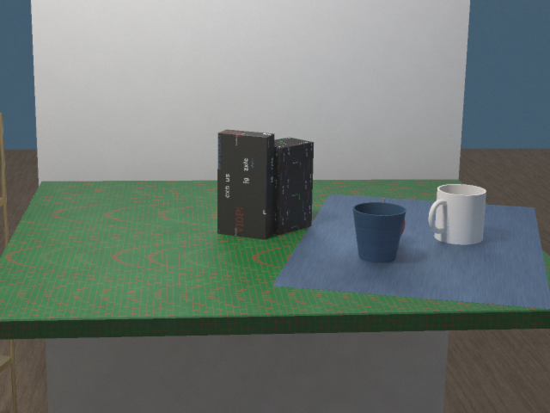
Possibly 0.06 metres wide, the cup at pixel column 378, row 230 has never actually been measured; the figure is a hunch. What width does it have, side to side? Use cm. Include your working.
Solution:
Distance ≈ 169.0 cm
Endpoints: (356, 232), (400, 232)
Size in pixels = 400 - 356 = 44 px
Focal length ≈ 1010 px
True size = distance * size in pixels / focal length = 169.0 * 44 / 1010 = 7.4 cm
